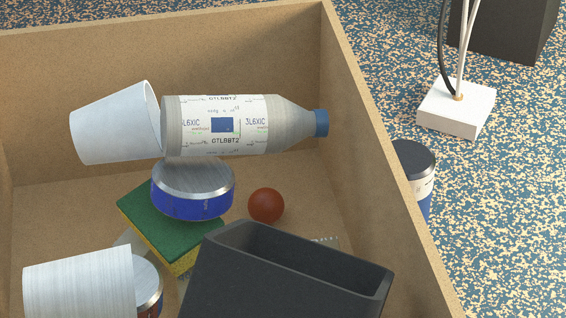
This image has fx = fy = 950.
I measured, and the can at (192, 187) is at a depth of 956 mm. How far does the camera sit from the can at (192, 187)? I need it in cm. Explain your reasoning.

Distance from the camera = 95.6 cm, as given
So the depth is 95.6 cm.
